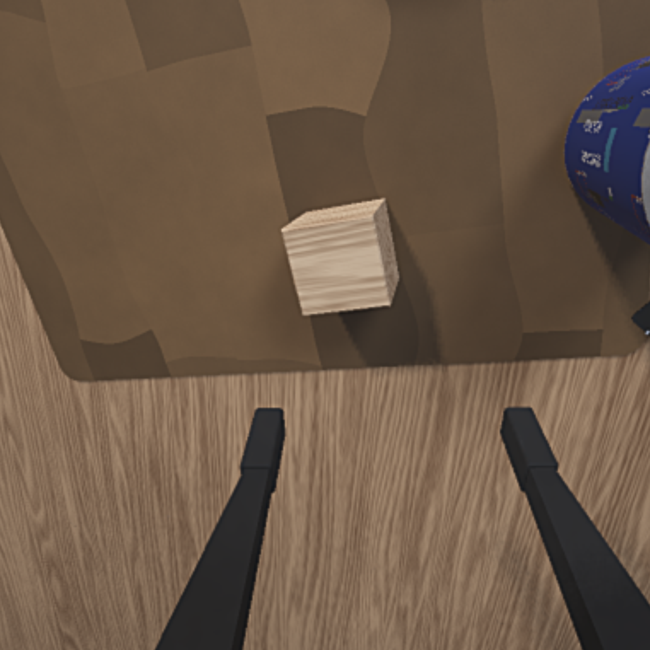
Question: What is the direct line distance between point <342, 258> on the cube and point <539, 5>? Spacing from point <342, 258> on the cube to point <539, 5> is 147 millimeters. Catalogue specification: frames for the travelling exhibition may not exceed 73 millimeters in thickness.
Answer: 147 millimeters

